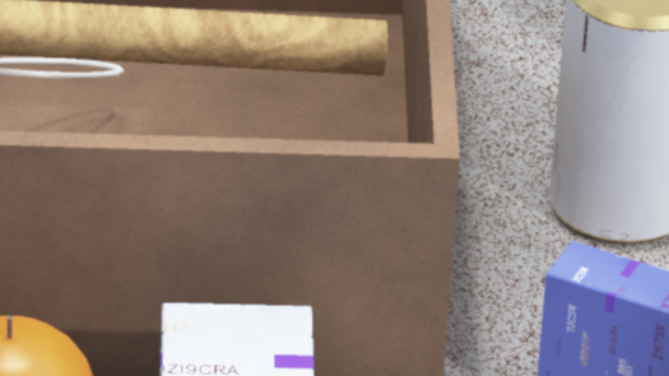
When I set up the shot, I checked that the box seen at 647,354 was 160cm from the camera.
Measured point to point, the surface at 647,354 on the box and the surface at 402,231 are 9cm apart.
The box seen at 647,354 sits 160cm from the camera.
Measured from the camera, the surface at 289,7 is 183cm away.
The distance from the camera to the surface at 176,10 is 168cm.
